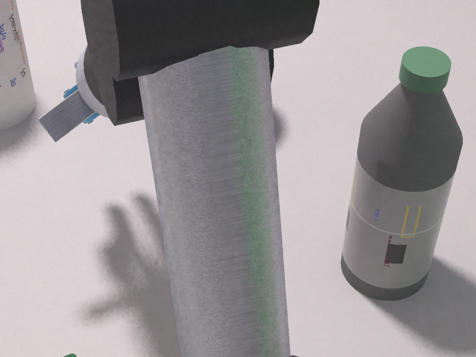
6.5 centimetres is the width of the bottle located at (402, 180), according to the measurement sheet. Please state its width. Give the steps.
True size = 6.5 cm, as given
No estimate is needed, so the answer is 6.5 cm.
